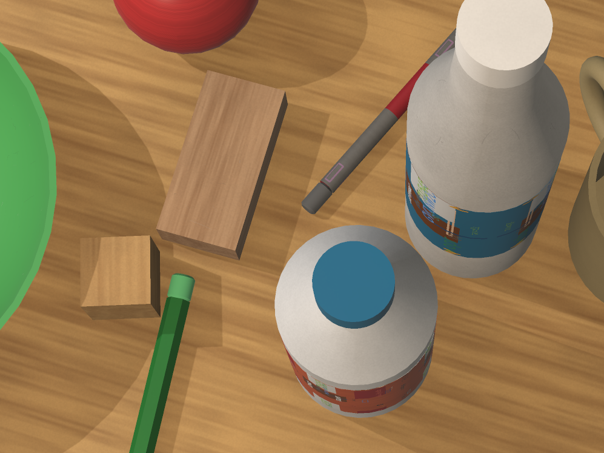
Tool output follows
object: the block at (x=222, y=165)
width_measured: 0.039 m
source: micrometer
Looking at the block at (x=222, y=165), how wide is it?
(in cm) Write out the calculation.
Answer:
Actual size = 3.9 cm, as given
Answer: 3.9 cm
